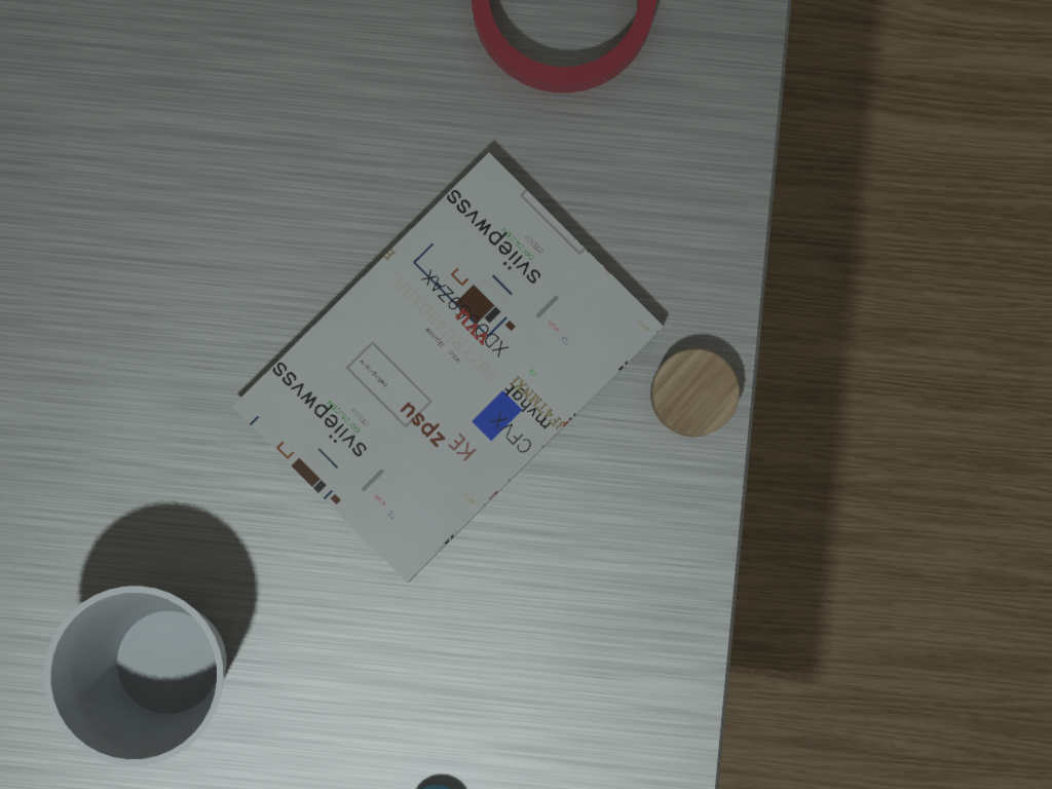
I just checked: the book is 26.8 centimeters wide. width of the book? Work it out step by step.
Real span ≈ 26.8 cm, as given
No estimate is needed, so the answer is 26.8 cm.
